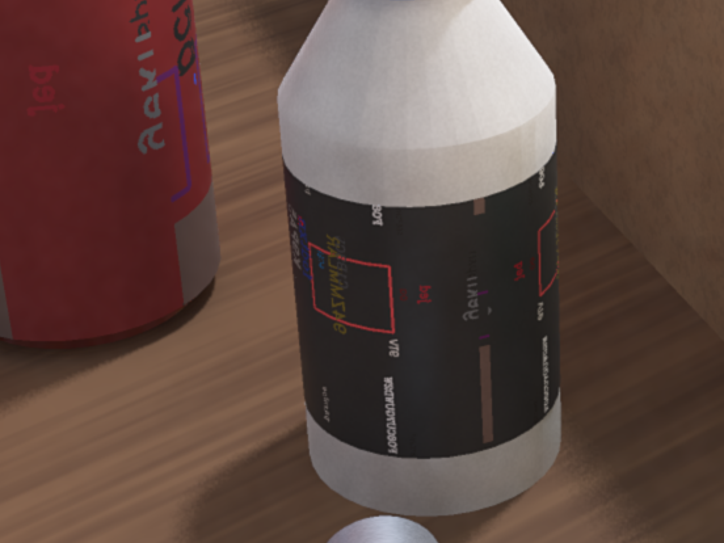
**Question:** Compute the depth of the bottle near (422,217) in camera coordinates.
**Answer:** 15.2in.

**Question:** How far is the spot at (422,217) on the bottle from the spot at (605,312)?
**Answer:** 4.6in.

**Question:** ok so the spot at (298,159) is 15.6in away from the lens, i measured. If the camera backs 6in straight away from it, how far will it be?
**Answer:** 21.6in.

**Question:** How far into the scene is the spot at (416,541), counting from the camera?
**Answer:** 15in.

